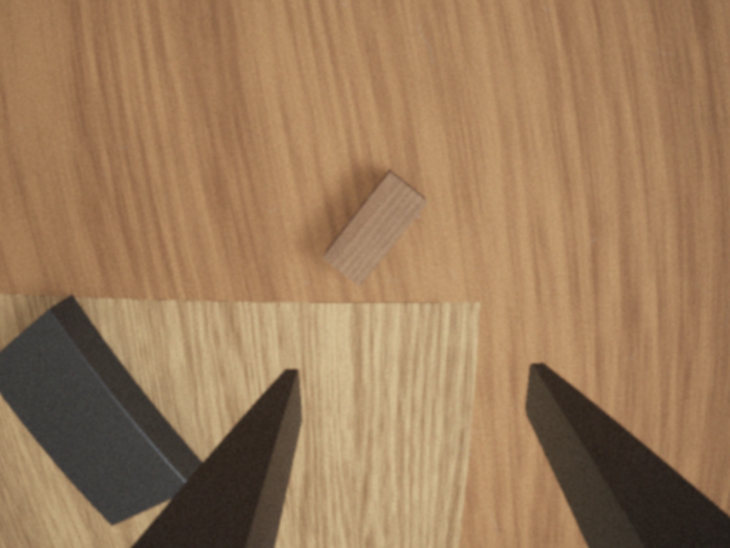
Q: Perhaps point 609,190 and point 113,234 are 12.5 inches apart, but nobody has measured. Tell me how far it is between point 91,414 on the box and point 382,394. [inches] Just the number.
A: 6.7
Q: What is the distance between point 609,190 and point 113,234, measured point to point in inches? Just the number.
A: 10.7
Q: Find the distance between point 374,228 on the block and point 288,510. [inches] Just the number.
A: 7.7
